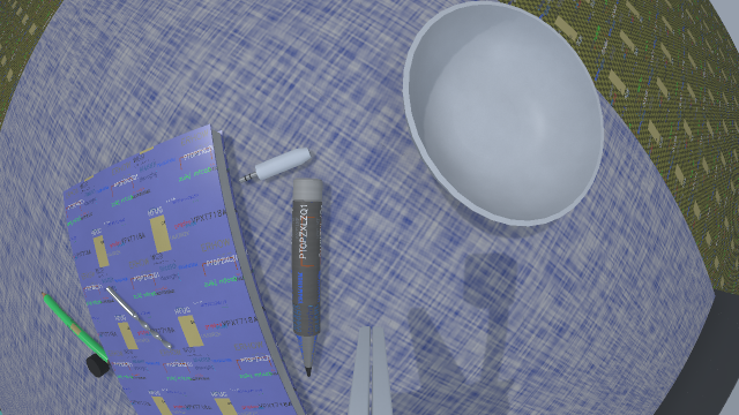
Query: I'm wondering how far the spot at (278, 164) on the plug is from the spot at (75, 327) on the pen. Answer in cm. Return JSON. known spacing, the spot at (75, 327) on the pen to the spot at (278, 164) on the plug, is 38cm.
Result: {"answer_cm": 38}
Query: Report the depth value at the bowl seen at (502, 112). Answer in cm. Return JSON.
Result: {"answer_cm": 25.7}
